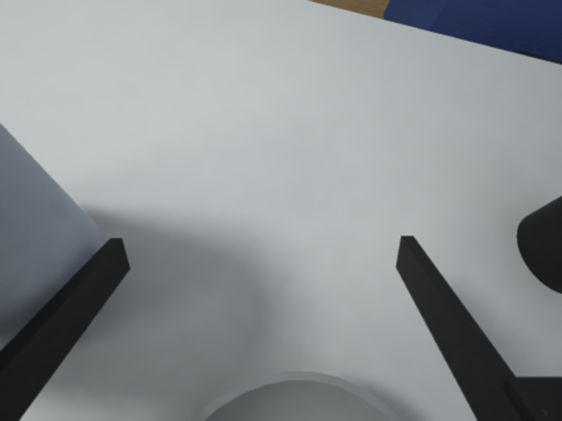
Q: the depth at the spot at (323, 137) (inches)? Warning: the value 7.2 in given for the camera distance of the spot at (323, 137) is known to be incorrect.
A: 7.7 in.
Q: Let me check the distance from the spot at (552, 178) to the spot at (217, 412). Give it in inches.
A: 10 in.
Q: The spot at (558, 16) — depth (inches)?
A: 46.3 in.
